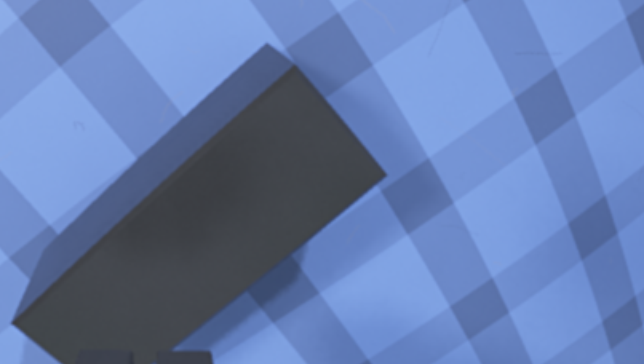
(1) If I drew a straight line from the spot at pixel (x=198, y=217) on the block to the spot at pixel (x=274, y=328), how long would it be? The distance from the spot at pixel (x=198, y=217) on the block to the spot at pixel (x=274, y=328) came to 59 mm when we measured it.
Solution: 59 mm.
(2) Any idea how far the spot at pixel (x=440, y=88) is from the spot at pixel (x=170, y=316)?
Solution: 77 mm.
